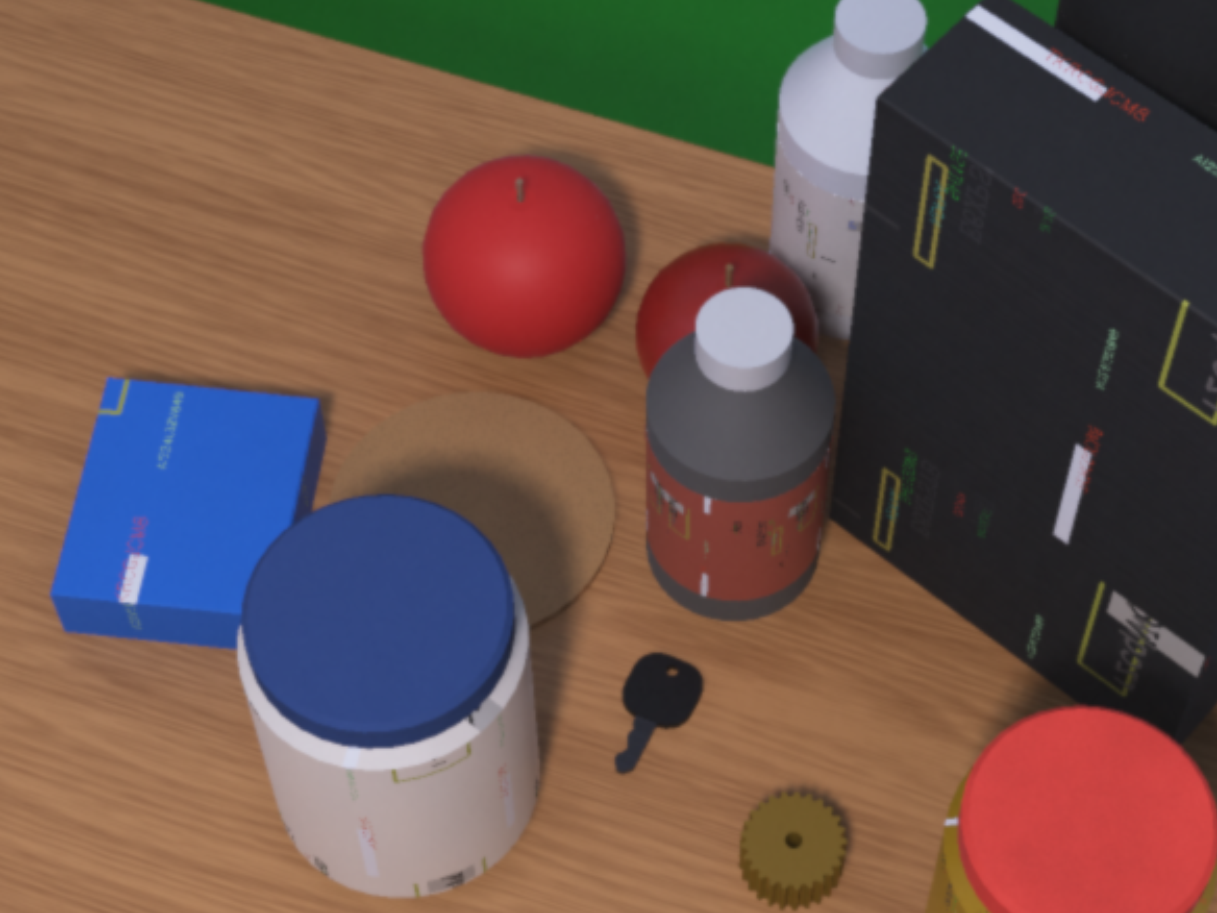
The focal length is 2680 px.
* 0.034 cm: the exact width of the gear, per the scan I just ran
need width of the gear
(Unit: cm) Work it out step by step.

0.034 cm can't be right, so I'll go by the picture.
Distance from the camera ≈ 86.5 cm
Edges: (740, 851), (845, 851)
Apparent size = 845 − 740 = 105 px
Actual size = distance from the camera × apparent size ÷ focal length = 86.5 × 105 ÷ 2680 = 3.4 cm
